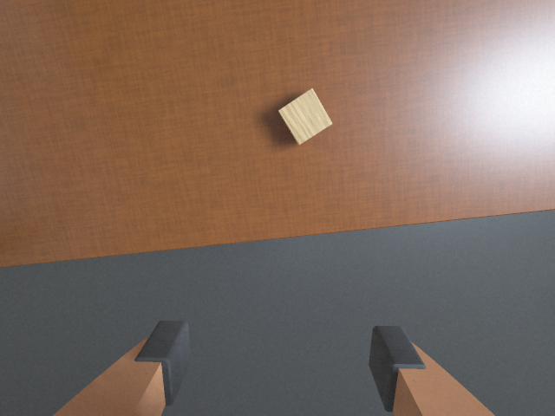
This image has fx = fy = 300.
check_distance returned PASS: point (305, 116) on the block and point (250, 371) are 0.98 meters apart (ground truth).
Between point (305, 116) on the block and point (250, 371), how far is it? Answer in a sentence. It's 0.98 meters.
